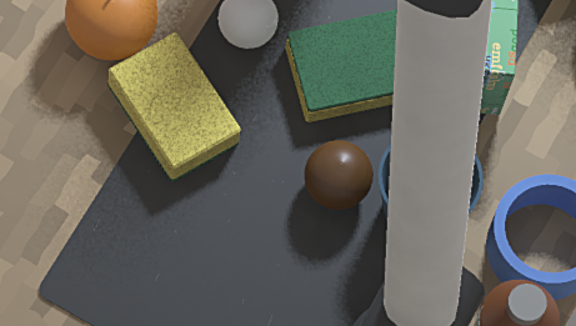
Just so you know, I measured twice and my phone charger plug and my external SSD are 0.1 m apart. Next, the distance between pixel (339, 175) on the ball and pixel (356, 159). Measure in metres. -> Pixel (339, 175) on the ball and pixel (356, 159) are 0.02 m apart.
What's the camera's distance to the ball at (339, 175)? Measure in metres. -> The ball at (339, 175) is at a depth of 2.39 m.
